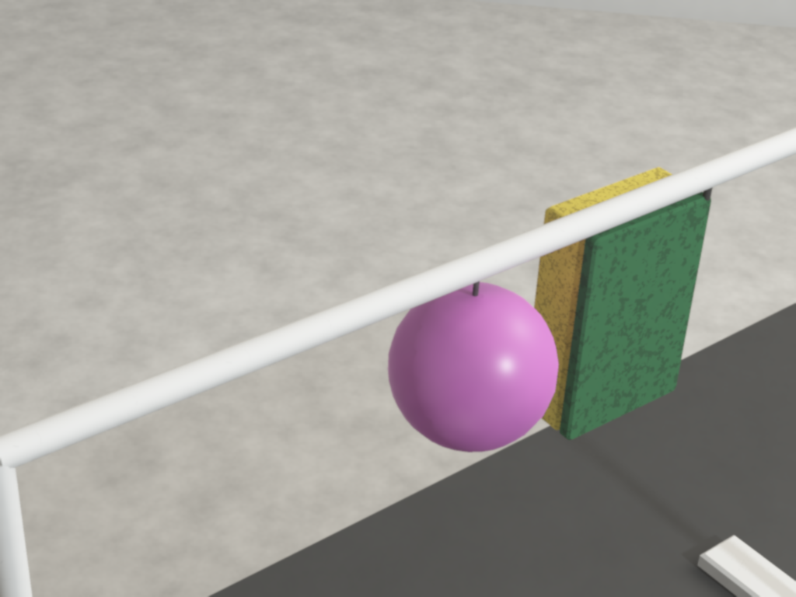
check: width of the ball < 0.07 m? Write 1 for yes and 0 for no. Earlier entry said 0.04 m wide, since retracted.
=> 1
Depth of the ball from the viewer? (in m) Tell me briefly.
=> The ball sits 0.46 m from the camera.
